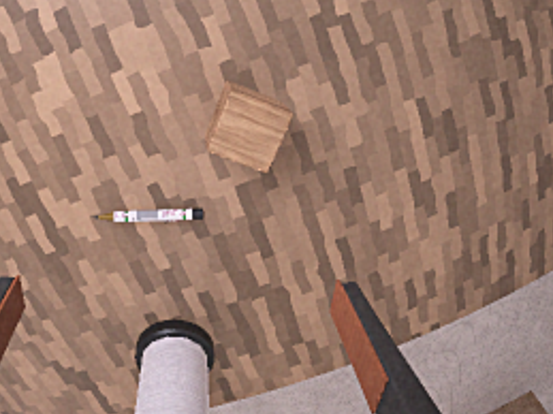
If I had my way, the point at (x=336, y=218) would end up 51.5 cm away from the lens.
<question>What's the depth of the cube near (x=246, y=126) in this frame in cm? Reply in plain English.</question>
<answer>Looks like 36.2 cm.</answer>
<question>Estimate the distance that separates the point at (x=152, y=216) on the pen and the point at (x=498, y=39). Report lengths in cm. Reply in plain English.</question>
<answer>Somewhere around 39.4 cm.</answer>
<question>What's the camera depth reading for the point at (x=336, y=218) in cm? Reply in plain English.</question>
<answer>Roughly 47.3 cm from the viewpoint.</answer>
